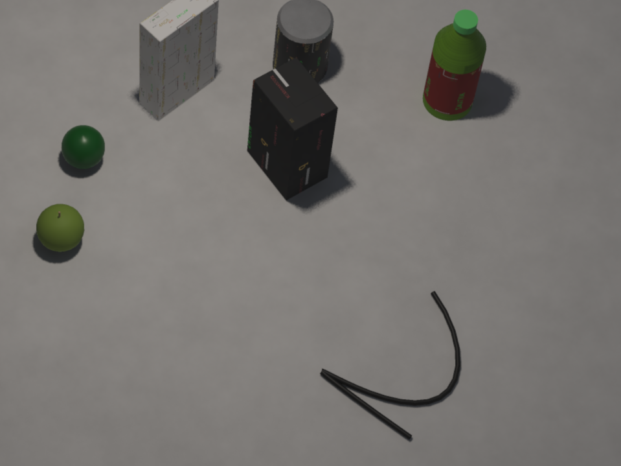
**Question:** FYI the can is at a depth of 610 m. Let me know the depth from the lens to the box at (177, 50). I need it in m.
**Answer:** Close to 2.64 m.

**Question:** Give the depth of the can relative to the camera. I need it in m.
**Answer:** 610 m can't be right. It looks like about 2.68 m.

